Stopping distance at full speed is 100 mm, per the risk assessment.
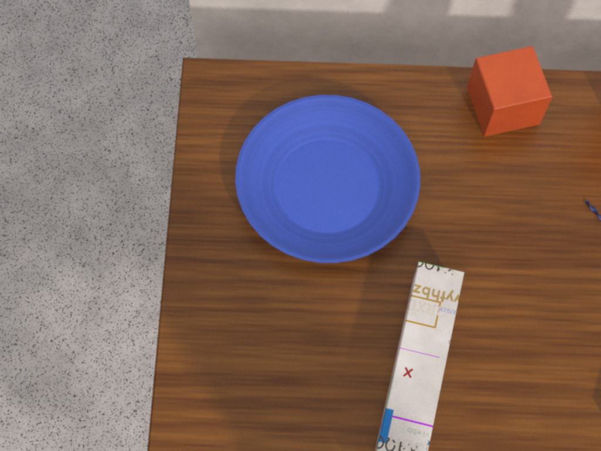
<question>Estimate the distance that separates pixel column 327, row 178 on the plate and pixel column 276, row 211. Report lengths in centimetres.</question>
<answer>Approximately 5.7 cm.</answer>
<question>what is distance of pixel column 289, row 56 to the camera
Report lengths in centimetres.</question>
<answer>The camera is 120.5 cm from pixel column 289, row 56.</answer>
